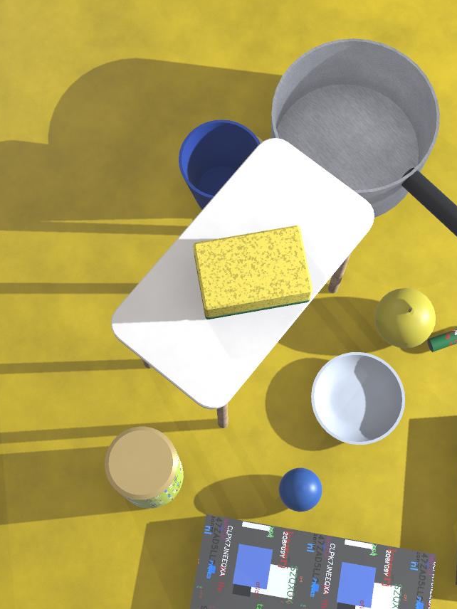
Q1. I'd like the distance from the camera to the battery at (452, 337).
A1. 1075 millimetres

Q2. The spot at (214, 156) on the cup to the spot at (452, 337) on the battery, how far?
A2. 315 millimetres

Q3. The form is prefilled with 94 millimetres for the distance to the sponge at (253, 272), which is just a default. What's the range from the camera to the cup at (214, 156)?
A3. 1115 millimetres

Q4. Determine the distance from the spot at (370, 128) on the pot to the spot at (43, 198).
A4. 366 millimetres

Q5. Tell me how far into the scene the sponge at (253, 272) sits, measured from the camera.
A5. 854 millimetres

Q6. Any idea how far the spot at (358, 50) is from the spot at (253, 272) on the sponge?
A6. 356 millimetres

